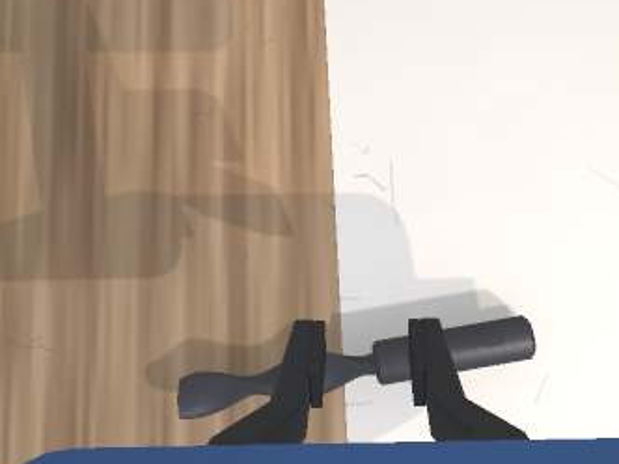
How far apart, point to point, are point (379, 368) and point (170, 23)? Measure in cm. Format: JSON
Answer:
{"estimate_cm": 11.1}
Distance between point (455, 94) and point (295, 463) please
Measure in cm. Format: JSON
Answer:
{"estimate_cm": 13.1}
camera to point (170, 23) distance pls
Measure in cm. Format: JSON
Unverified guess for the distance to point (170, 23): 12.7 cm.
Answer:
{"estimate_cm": 18.8}
